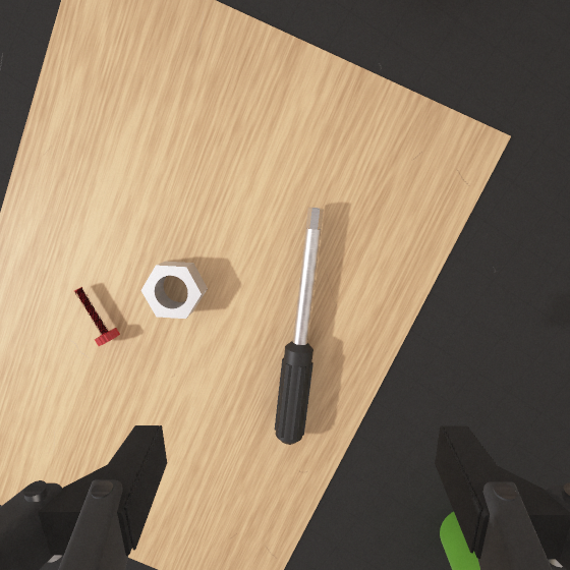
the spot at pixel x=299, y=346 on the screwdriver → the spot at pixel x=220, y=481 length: 9.7 cm.
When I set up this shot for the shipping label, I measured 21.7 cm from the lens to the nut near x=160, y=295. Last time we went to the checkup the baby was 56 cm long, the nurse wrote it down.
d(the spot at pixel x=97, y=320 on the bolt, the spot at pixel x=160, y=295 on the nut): 3.6 cm.
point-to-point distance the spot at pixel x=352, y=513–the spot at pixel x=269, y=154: 20.1 cm.
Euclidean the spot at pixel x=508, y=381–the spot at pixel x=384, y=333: 7 cm.
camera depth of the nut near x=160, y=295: 21.7 cm.
